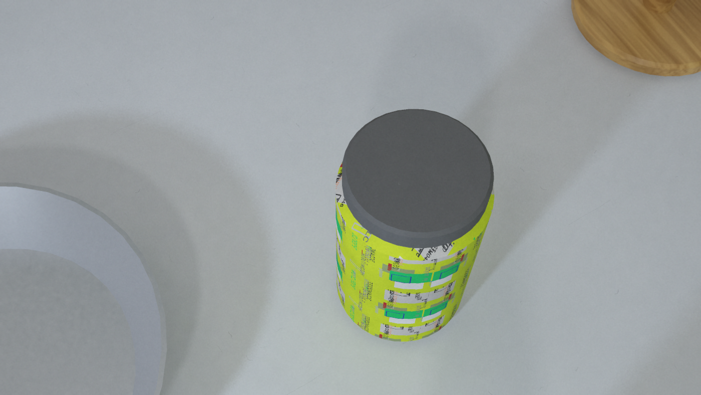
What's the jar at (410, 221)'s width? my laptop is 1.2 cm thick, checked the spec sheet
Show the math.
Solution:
Distance ≈ 39.7 cm
Edge pixels: (336, 225), (486, 225)
Size in the image = 486 − 336 = 150 px
Focal length ≈ 770 px
Physical size = distance × size in the image ÷ focal length = 39.7 × 150 ÷ 770 = 7.7 cm
